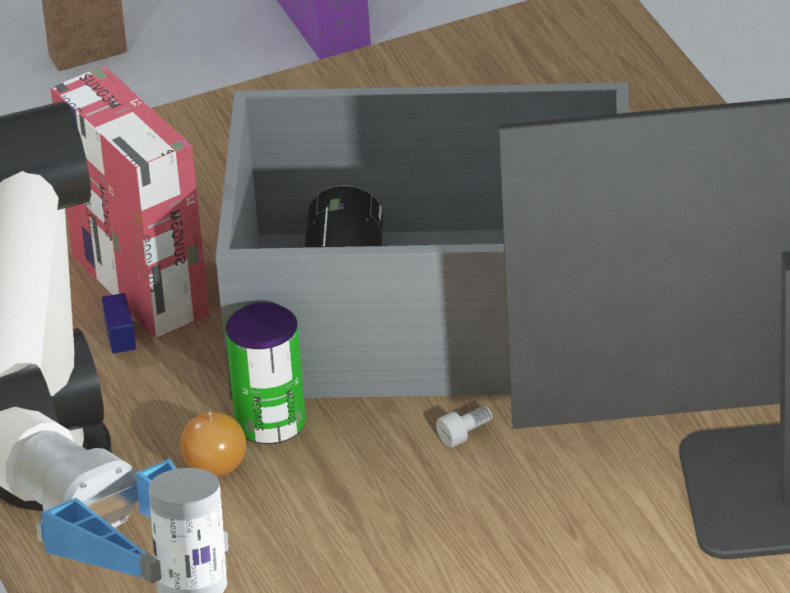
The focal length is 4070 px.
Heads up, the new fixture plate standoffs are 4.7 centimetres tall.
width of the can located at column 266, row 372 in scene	6 centimetres
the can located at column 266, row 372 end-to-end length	13 centimetres
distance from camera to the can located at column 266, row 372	372 centimetres
